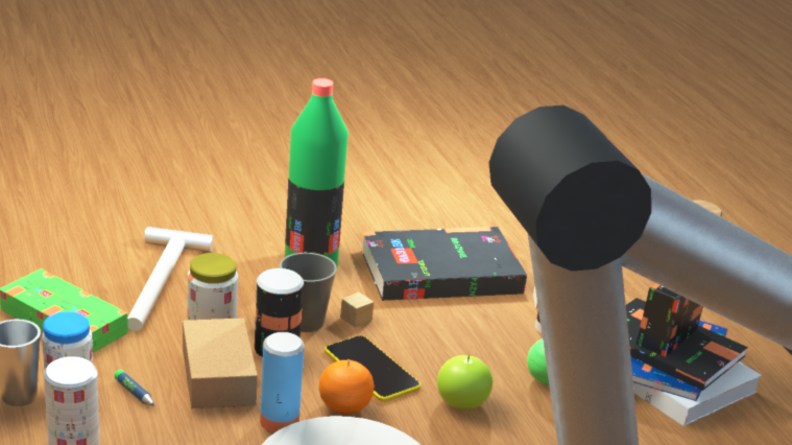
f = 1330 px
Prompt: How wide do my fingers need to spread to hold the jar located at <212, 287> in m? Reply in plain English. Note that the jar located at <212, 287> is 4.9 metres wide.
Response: Roughly 0.07 metres. The 4.9 metres figure must have the wrong number or unit.

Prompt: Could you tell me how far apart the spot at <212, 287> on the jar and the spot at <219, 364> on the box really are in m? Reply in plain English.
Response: Roughly 0.16 metres.

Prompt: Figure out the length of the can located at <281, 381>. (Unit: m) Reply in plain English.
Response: Around 0.13 metres long.

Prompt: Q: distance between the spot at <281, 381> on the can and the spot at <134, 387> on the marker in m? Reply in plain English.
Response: Estimated: 0.23 metres.

